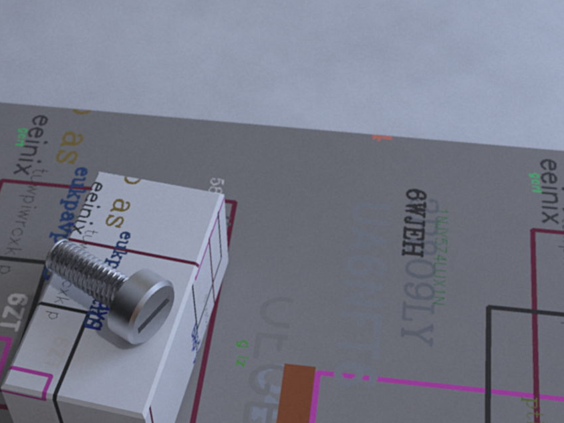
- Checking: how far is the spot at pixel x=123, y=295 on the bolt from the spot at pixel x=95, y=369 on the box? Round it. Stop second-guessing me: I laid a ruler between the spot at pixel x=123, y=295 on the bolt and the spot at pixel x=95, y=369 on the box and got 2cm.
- The stated value is 2cm.
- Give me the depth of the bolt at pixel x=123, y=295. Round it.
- 25cm.
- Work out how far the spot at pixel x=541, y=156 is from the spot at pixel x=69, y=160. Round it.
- Straight line: 14cm.
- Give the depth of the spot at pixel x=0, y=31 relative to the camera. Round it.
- That's 43cm.
